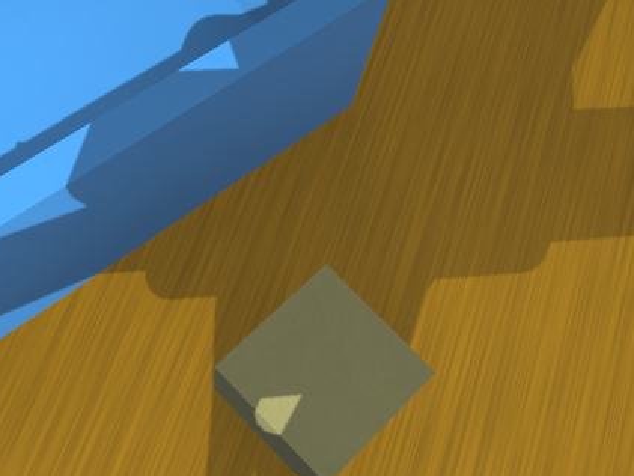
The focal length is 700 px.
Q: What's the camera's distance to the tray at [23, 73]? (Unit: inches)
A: 5.5 inches
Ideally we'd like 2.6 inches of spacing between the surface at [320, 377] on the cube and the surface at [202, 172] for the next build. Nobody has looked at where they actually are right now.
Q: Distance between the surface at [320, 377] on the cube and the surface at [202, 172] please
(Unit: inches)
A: 1.7 inches
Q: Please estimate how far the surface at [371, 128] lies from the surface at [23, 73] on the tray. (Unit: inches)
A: 2.8 inches
